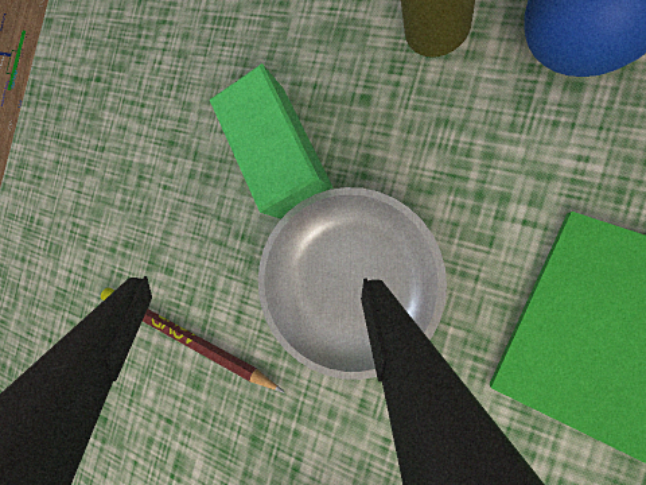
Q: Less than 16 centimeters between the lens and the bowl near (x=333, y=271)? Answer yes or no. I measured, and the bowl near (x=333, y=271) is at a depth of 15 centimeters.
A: yes
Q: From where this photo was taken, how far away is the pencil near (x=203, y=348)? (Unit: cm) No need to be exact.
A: 16 centimeters
